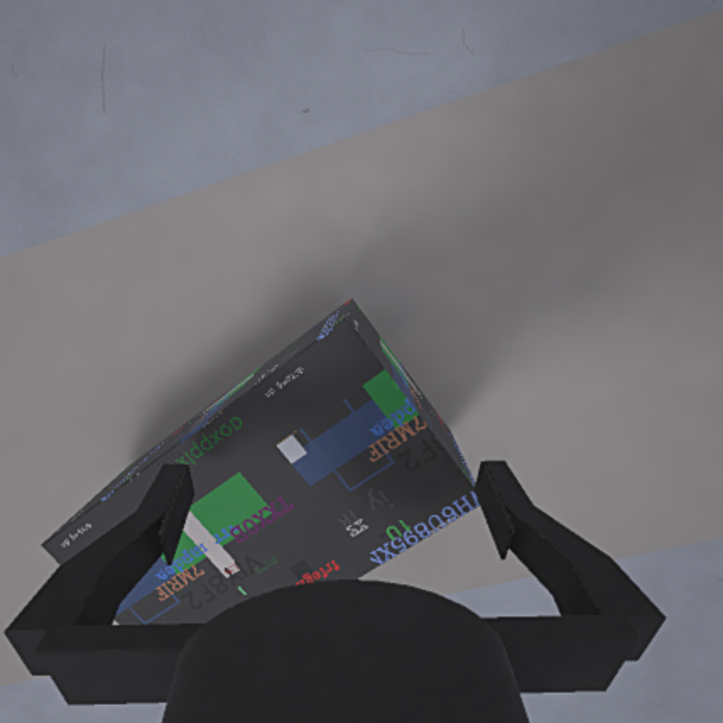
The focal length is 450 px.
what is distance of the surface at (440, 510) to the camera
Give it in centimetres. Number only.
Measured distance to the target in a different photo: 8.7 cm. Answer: 17
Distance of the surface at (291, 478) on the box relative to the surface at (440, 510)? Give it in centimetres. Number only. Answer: 5.7
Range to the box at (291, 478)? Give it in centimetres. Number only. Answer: 16.7
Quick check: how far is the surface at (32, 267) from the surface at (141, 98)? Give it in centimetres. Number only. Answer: 9.9
